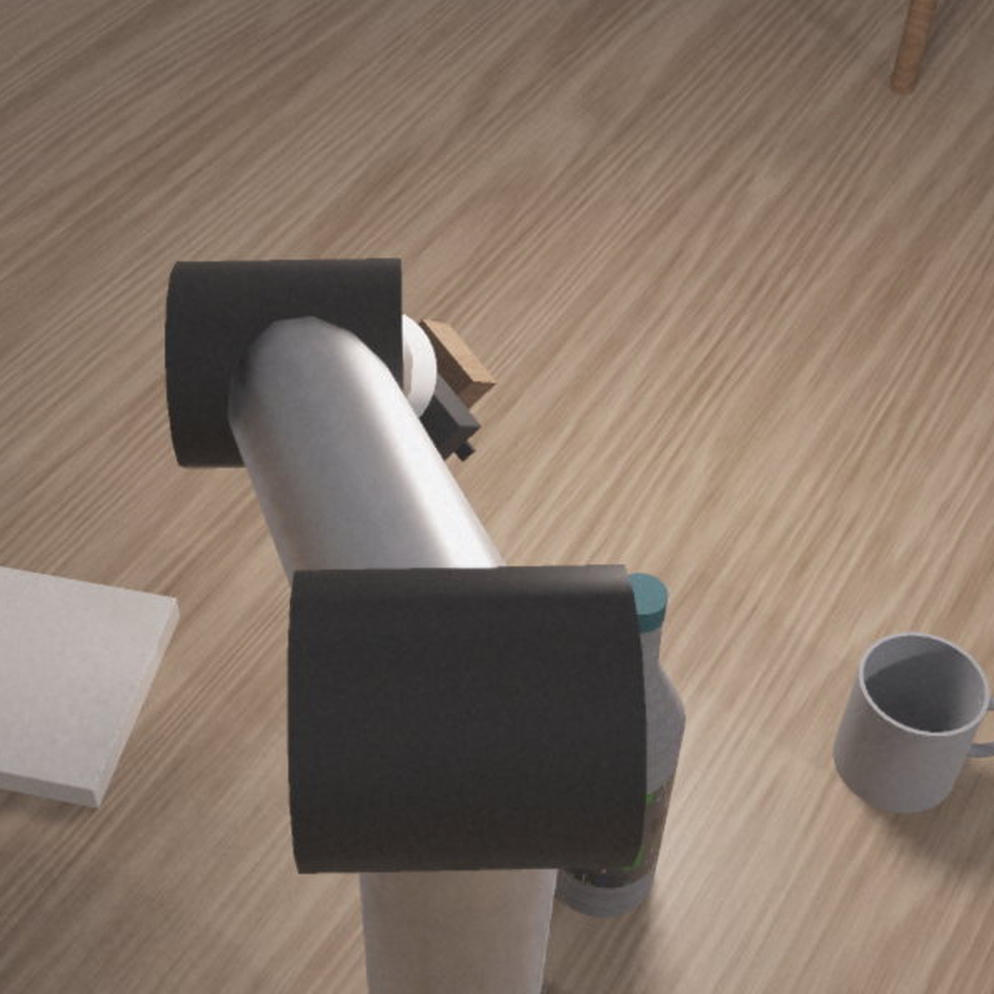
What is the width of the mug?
12.6 centimeters
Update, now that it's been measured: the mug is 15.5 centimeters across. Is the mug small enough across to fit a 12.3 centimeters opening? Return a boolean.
false
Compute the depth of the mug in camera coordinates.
142.8 centimeters
